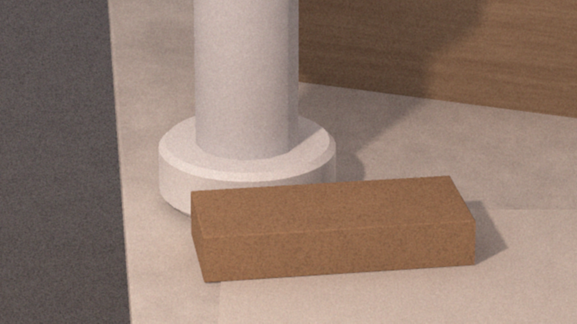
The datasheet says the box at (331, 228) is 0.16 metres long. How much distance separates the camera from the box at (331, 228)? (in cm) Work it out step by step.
Real span ≈ 16.0 cm, as given
Edge pixels: (193, 237), (474, 220)
Span in pixels = √((474 - 193)² + (237 - 220)²) = 282 px
Focal length ≈ 2130 px
Depth = focal length · real span / span in pixels = 2130 · 16.0 / 282 = 120.9 cm
